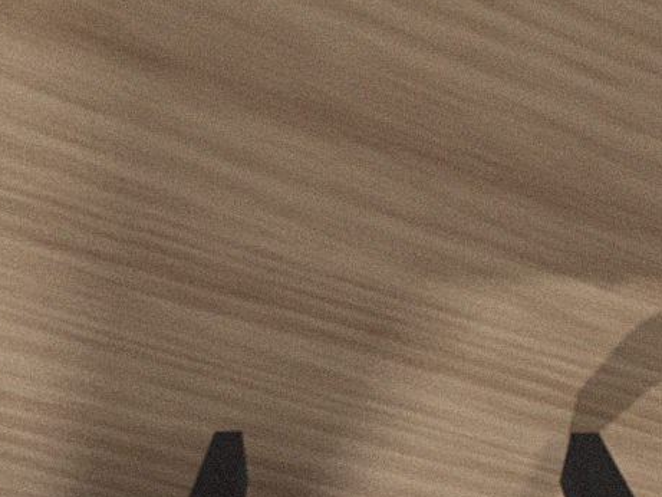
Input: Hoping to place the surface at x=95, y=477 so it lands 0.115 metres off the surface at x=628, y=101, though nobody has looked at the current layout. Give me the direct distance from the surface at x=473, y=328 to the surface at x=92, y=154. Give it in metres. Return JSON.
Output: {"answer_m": 0.081}
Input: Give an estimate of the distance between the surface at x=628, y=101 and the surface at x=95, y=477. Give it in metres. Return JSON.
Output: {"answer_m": 0.149}
